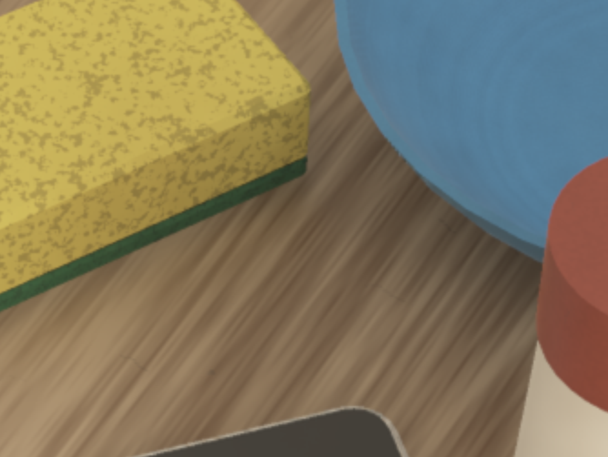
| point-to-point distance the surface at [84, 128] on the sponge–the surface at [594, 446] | 15 inches |
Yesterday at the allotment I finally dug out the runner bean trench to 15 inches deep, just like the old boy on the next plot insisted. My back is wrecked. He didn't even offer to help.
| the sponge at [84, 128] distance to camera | 29.4 inches |
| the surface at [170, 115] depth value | 29.5 inches |
